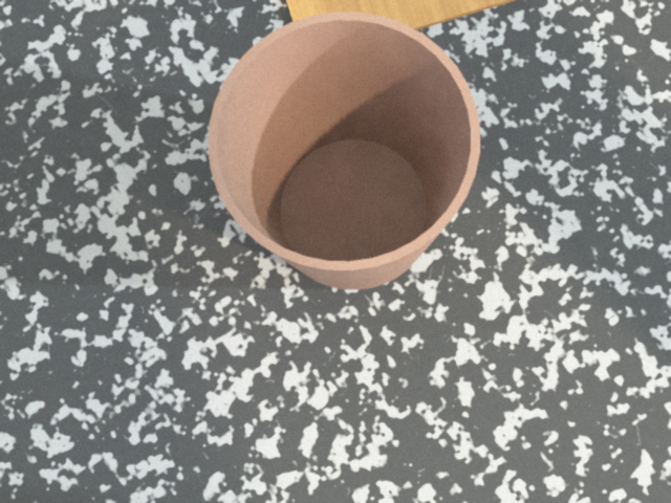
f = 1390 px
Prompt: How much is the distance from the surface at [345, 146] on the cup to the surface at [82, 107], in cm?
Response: They're about 11 centimetres apart.

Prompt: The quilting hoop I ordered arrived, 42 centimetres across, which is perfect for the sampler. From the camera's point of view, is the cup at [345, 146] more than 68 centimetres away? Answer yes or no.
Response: No.

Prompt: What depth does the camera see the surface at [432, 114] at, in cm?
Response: Estimated at 48 centimetres.

